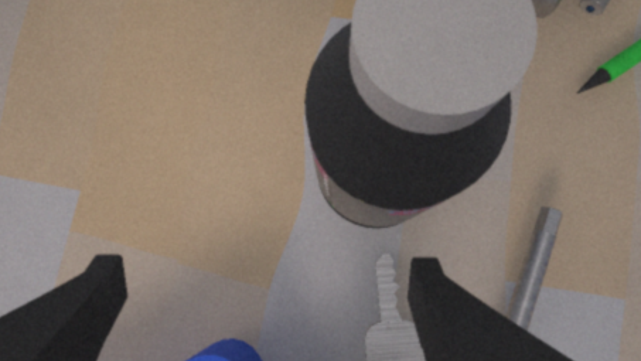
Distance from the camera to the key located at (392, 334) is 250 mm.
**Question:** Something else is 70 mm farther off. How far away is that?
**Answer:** That comes to 320 mm.

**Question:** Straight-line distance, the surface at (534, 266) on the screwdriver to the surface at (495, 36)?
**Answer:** Straight line: 166 mm.

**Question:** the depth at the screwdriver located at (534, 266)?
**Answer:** 239 mm.

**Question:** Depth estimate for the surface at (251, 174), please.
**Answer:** 267 mm.

